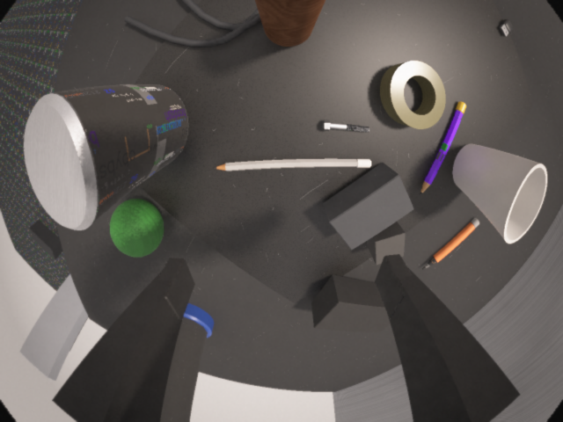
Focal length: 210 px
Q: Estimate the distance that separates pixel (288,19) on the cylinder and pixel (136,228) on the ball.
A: about 18.1 centimetres
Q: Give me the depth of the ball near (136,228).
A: about 14.8 centimetres
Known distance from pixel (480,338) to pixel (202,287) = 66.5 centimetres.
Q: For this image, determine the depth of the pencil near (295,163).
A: about 16.3 centimetres
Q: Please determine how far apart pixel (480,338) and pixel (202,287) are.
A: 66.5 centimetres
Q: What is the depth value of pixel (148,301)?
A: about 6.5 centimetres
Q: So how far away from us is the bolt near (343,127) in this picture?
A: about 14.7 centimetres
